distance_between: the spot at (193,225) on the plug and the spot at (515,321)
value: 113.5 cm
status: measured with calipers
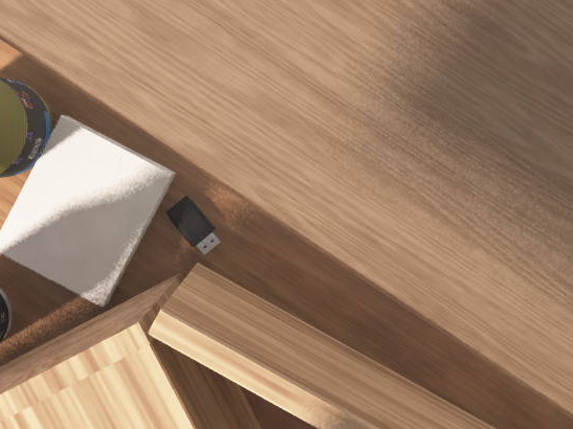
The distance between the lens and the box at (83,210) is 158.6 cm.
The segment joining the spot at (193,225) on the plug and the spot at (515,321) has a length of 113.5 cm.
